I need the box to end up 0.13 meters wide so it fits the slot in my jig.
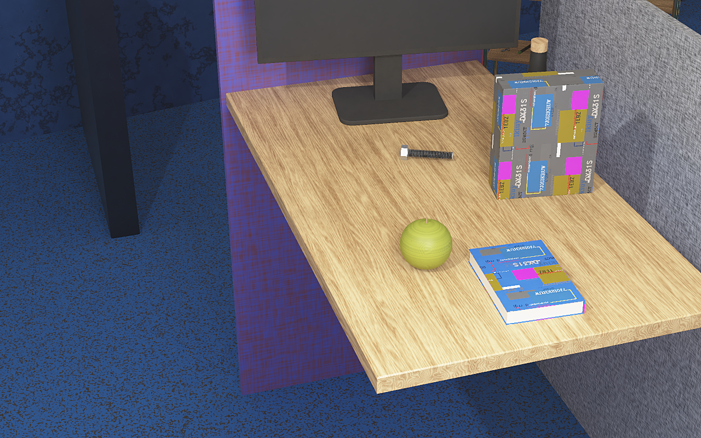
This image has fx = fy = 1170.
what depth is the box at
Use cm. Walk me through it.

Physical span ≈ 18.2 cm
Opposite edges: (491, 131), (597, 137)
Span in pixels = √((597 - 491)² + (137 - 131)²) = 106 px
Distance from the camera = focal length · physical span / span in pixels = 1170 · 18.2 / 106 = 200.9 cm
